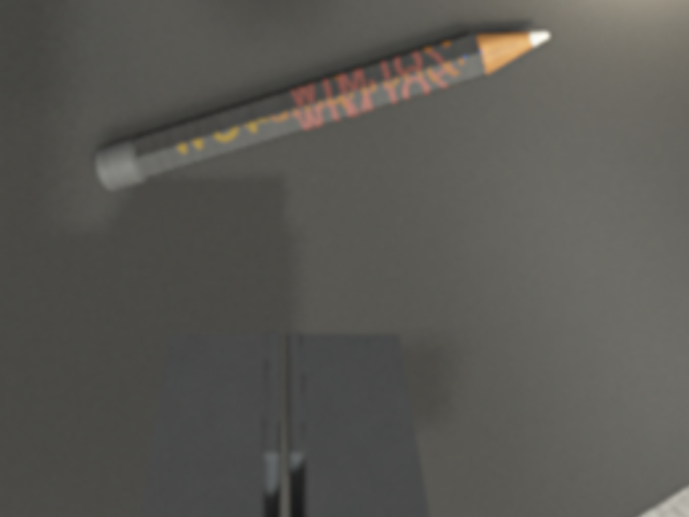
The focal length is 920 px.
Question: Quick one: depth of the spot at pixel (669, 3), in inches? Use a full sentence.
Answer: The camera sees the spot at pixel (669, 3) at a depth of 7.6 inches.

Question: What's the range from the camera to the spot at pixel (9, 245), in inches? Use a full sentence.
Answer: The distance from the camera to the spot at pixel (9, 245) is 8.4 inches.

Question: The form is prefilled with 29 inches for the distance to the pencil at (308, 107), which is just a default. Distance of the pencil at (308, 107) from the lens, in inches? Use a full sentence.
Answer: The camera sees the pencil at (308, 107) at a depth of 7.5 inches.

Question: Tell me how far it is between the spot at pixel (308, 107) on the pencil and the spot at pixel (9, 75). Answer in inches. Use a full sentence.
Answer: The Euclidean distance from the spot at pixel (308, 107) on the pencil to the spot at pixel (9, 75) measures 2.5 inches.

